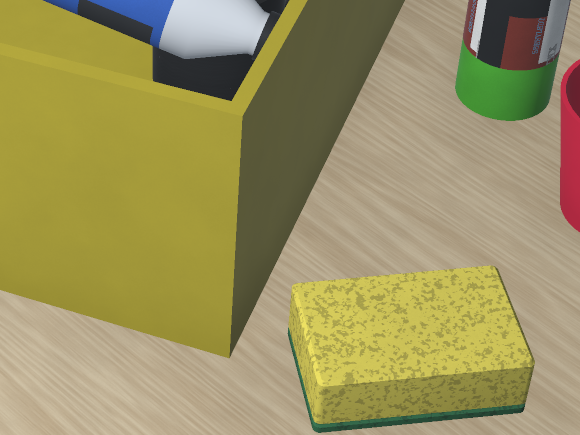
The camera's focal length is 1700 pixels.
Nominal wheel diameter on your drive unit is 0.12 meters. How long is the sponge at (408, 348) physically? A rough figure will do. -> about 0.12 meters
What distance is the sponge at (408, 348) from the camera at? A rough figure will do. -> about 0.87 meters
